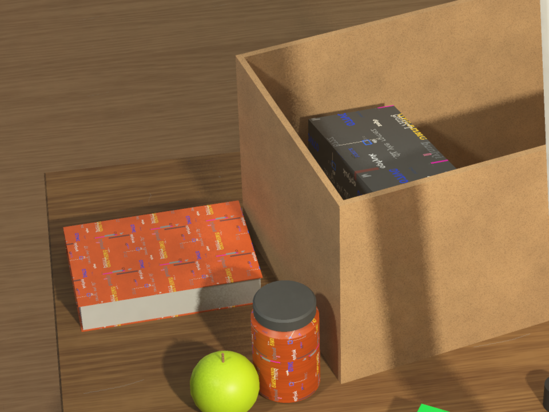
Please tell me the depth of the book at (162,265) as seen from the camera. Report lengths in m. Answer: ~1.89m
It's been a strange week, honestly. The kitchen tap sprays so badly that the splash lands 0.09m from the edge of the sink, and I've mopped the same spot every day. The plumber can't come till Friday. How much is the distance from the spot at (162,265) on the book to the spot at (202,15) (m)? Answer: ~1.6m
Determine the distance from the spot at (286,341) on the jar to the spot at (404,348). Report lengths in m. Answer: ~0.14m
